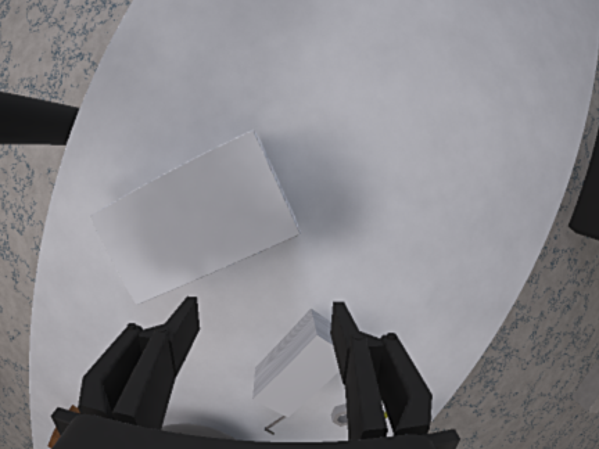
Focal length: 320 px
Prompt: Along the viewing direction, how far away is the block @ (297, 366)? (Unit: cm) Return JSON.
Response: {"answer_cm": 27.2}

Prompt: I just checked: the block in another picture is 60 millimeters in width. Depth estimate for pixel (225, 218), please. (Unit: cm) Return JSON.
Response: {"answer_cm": 22.3}

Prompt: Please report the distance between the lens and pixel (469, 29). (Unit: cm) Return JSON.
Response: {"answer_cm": 27.3}

